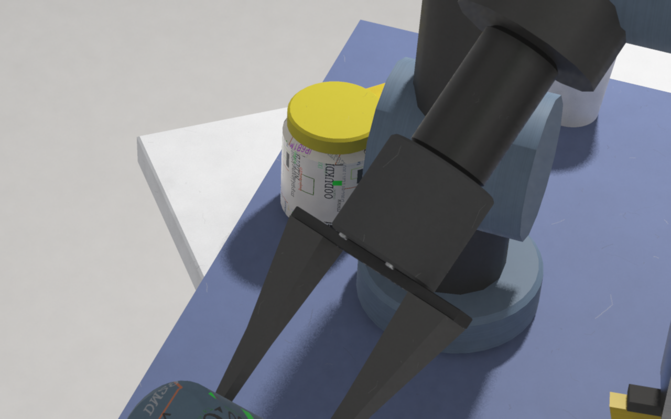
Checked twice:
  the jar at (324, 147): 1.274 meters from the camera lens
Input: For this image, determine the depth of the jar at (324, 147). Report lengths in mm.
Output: 1274 mm
